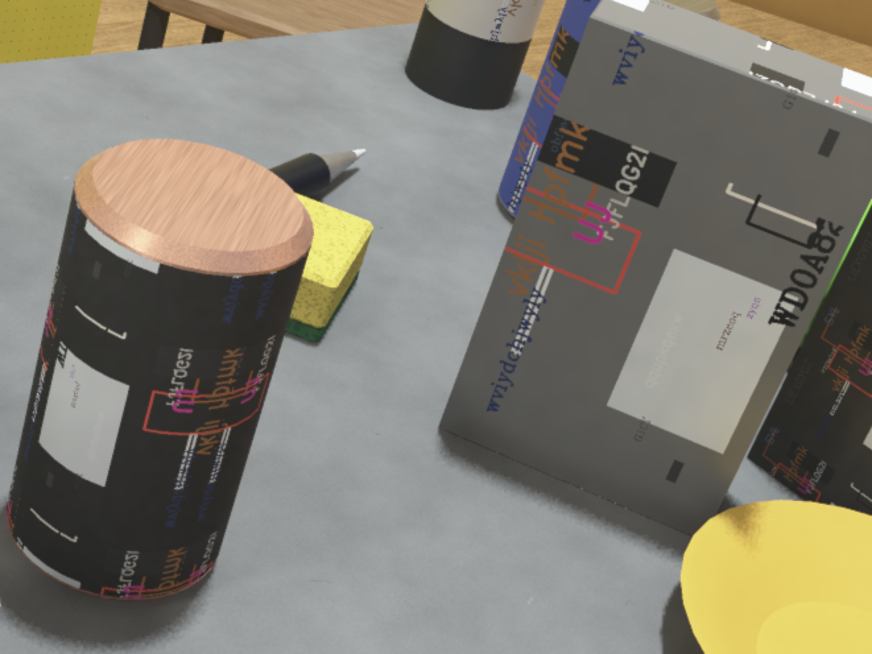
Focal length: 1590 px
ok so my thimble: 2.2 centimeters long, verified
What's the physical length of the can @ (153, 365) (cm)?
13.3 centimeters
